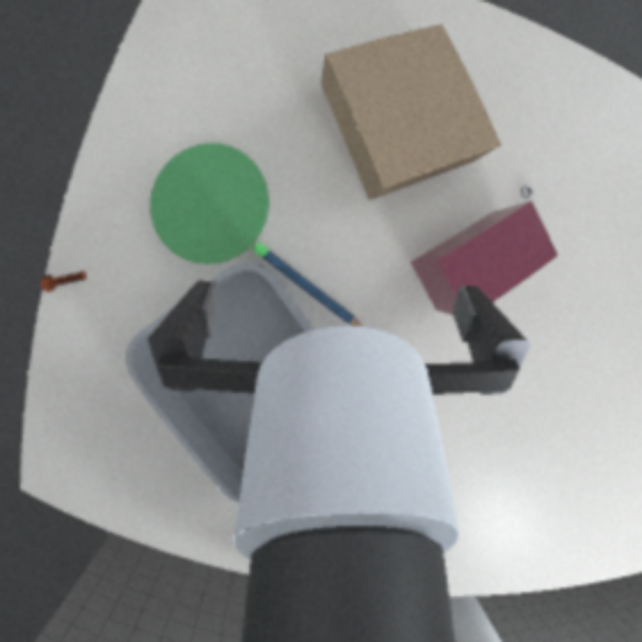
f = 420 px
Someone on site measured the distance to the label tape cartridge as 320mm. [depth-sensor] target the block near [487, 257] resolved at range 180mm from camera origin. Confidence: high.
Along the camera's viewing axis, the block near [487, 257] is 180mm out.
